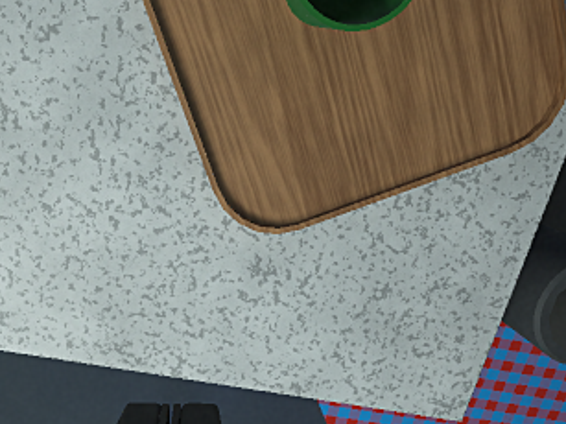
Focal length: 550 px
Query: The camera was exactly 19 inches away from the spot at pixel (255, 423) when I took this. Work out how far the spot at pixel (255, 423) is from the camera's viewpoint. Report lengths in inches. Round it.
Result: Relative to the camera, the spot at pixel (255, 423) sits at a depth of 19 inches.
